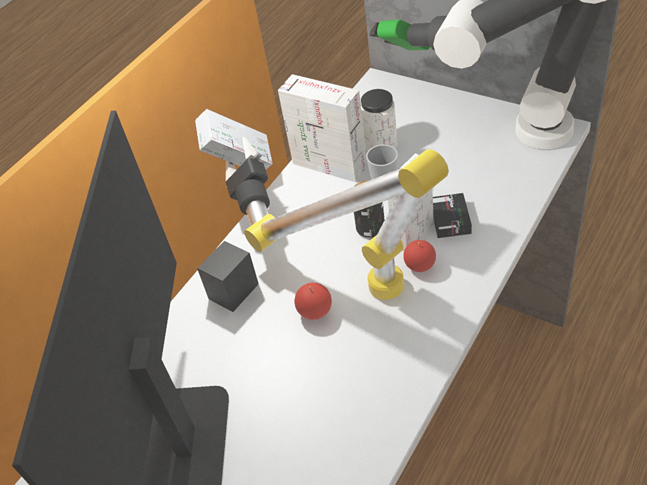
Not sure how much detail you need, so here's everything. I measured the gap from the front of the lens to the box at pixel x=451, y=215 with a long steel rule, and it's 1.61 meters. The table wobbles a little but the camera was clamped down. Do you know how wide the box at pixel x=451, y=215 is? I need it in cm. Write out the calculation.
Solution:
Depth ≈ 161.0 cm, as given
Endpoints: (434, 217), (468, 213)
Apparent size = sqrt((468 - 434)^2 + (217 - 213)^2) = 34 px
Focal length ≈ 790 px
Real size = depth * apparent size / focal length = 161.0 * 34 / 790 = 6.9 cm
